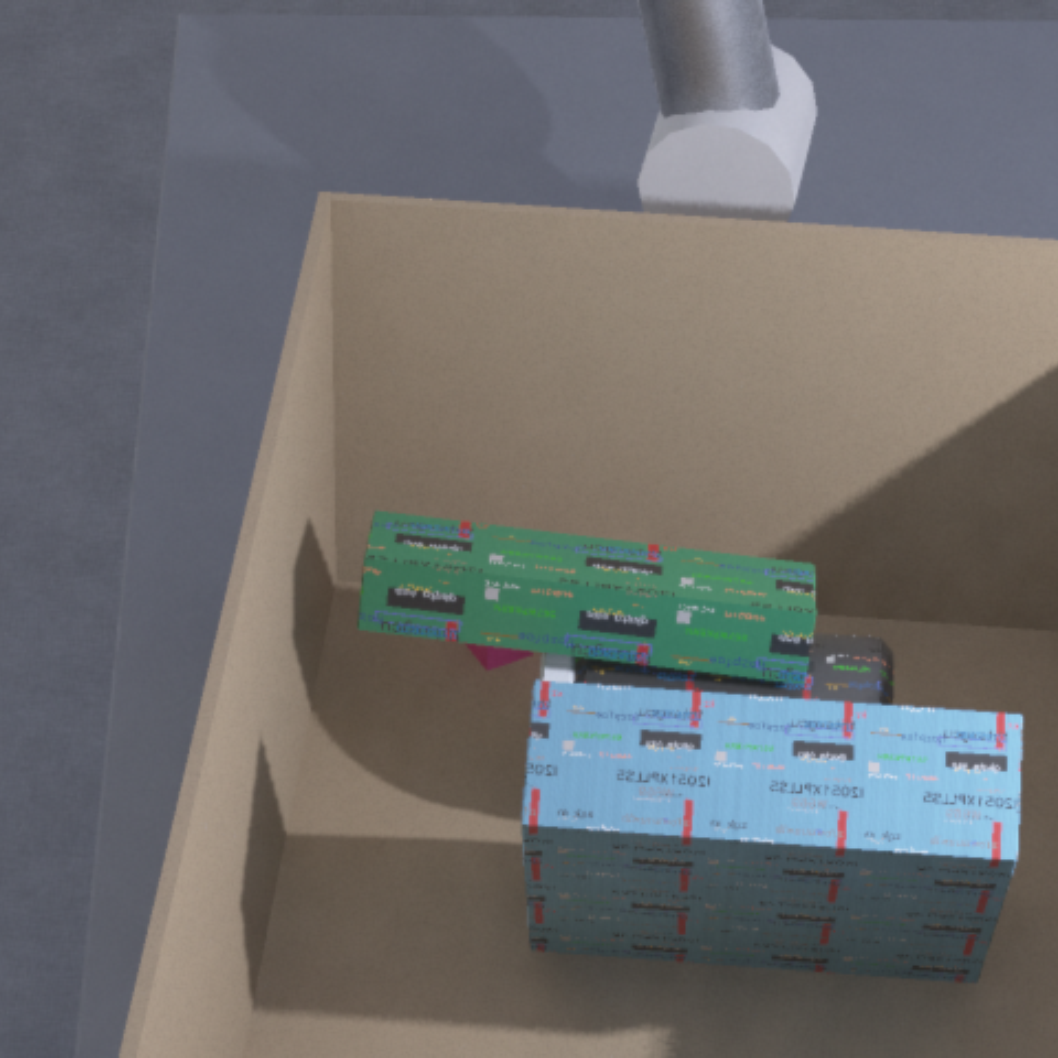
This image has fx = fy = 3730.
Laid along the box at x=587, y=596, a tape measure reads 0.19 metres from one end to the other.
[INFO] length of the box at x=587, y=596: 0.19 metres
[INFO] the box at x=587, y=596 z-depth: 1.57 metres
